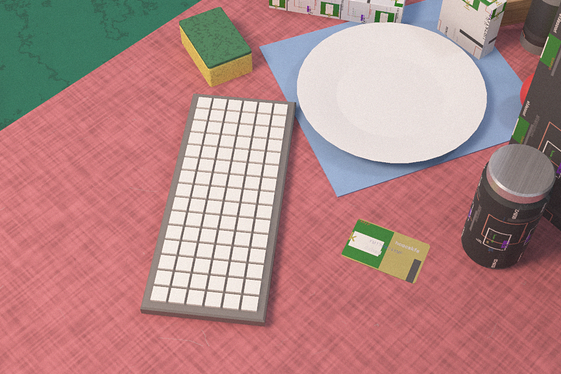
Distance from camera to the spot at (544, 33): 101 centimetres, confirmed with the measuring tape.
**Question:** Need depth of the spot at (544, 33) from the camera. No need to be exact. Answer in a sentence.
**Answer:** You said it's 101 centimetres.

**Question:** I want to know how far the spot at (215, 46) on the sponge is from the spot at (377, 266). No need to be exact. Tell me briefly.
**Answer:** 35 centimetres

